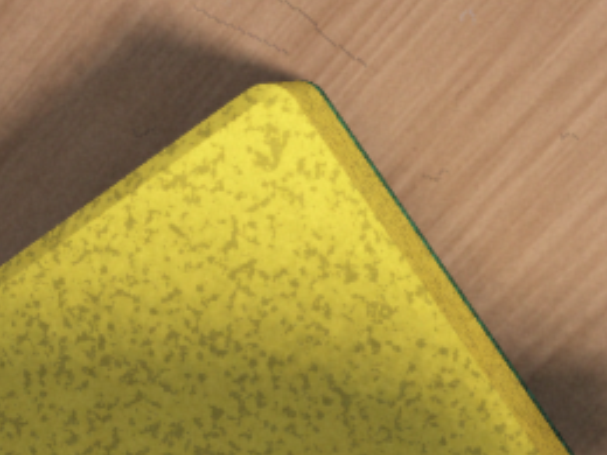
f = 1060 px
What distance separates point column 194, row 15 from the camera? ~6 in
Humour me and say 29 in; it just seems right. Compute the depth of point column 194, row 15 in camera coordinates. ~6 in
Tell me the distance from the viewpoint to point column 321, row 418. ~5 in
